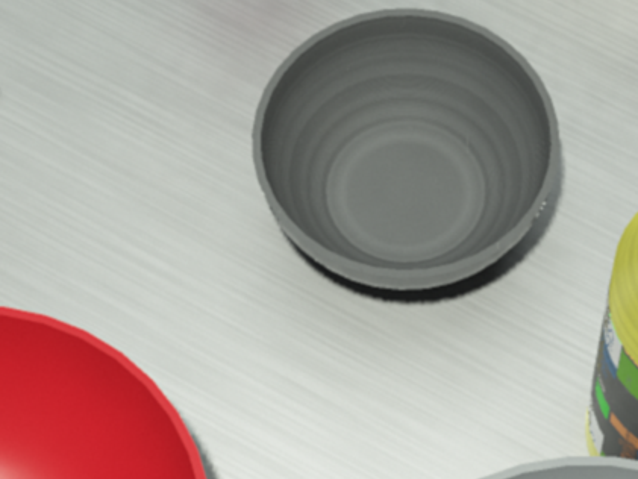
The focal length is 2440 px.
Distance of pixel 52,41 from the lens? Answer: Its depth is about 91cm.
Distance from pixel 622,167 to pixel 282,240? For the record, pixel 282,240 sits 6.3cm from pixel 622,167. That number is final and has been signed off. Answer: Straight line: 6.3cm.
